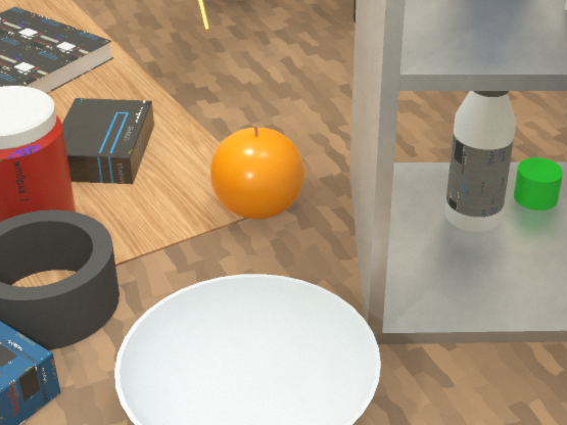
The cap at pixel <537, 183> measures 3.6 cm across.
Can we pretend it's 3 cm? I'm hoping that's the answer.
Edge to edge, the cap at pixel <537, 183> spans 3.6 cm.
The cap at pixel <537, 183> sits 80.8 cm from the camera.
